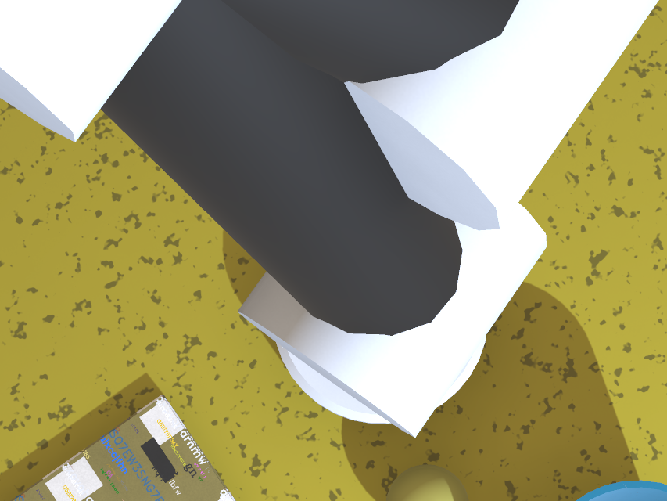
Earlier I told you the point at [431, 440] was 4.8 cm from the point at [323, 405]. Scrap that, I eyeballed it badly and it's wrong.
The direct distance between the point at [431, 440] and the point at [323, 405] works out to 6.4 cm.
